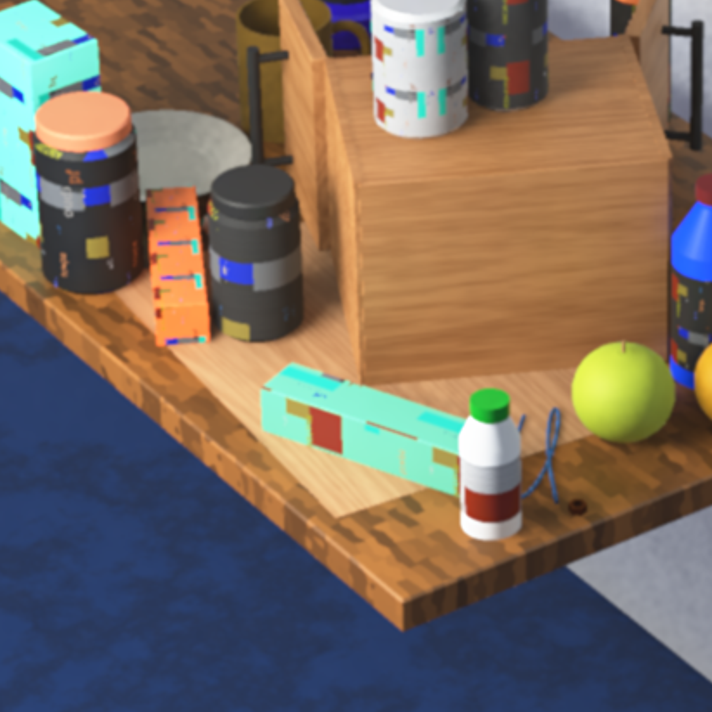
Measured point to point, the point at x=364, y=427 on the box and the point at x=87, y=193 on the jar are 0.35 meters apart.
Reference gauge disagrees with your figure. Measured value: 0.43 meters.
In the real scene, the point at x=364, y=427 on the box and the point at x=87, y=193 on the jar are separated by 0.43 meters, point to point.
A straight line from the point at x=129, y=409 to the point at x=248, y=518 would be 0.31 meters long.
